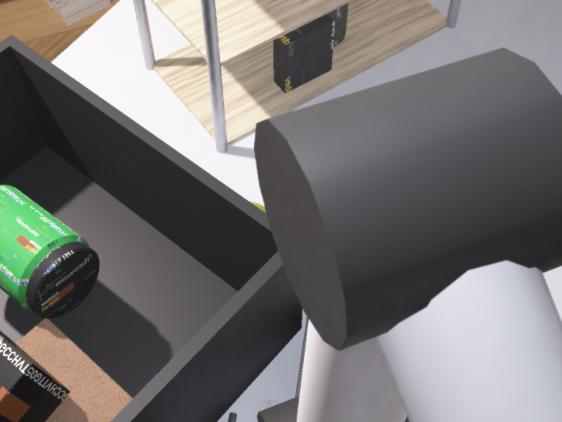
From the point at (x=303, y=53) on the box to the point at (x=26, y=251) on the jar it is 425 mm.
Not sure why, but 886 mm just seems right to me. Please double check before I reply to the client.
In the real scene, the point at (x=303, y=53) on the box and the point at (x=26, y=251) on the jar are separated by 425 mm, point to point.
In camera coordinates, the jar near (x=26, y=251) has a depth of 753 mm.
